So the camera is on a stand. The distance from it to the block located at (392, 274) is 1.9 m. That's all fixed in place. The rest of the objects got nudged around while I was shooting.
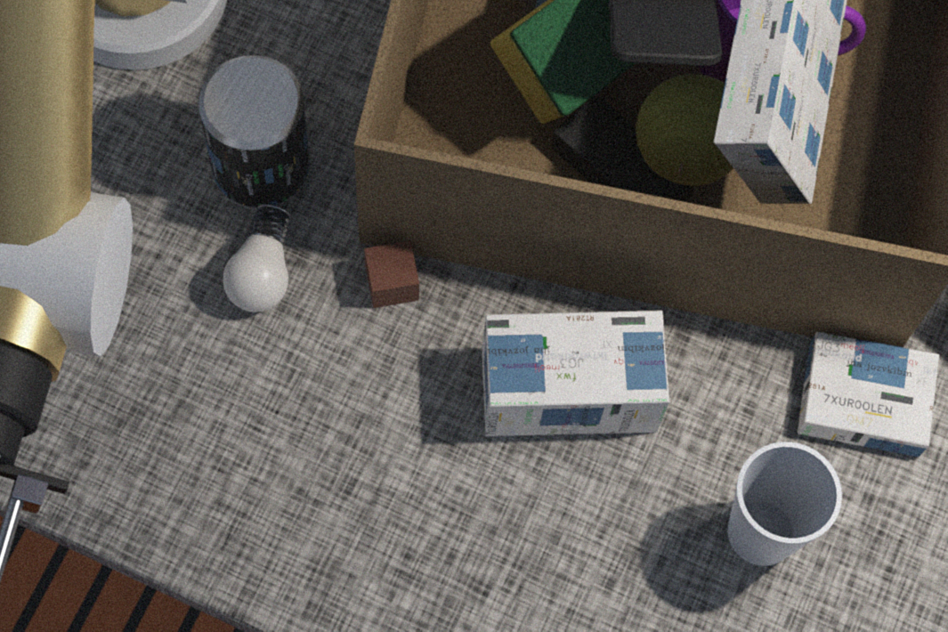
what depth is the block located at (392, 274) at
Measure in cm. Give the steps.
Distance from the camera ~ 190.0 cm (your figure)
No estimate is needed, so the answer is 190.0 cm.
